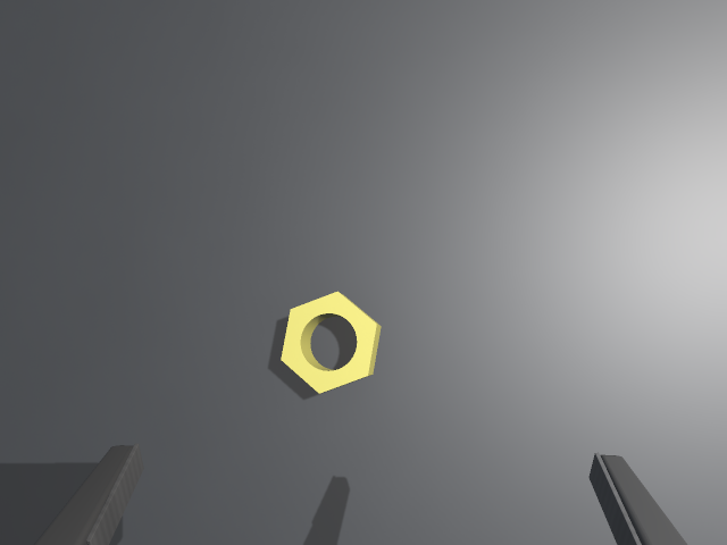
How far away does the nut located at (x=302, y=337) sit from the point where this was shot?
262 mm
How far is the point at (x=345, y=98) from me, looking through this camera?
293 mm
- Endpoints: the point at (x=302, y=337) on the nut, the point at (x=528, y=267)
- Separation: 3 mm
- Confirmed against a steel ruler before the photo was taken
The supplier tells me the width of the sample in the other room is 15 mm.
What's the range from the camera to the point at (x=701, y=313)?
260 mm
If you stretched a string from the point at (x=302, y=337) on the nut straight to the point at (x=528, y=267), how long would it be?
About 107 mm, going by the photo. Is 3 mm a typo?
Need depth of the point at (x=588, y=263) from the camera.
268 mm
